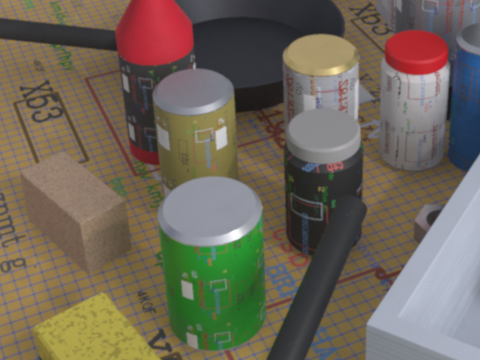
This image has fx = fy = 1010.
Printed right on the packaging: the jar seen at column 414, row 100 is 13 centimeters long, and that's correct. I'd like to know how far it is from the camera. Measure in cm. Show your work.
True span = 13.0 cm (from the question)
Endpoints: (411, 171), (416, 30)
Span in pixels = √((416 - 411)² + (171 - 30)²) = 141 px
Distance = focal length × true span / span in pixels = 1010 × 13.0 / 141 = 93.1 cm
